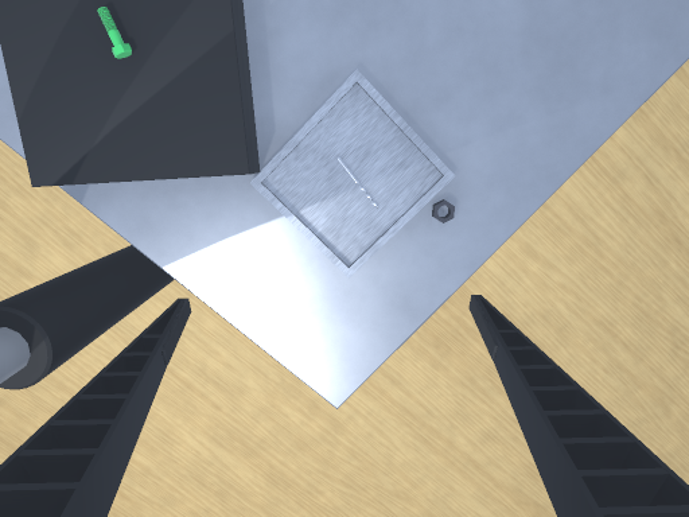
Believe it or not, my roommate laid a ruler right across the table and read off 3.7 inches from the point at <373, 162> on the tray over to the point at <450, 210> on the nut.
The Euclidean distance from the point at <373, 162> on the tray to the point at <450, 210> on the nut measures 3.7 inches.
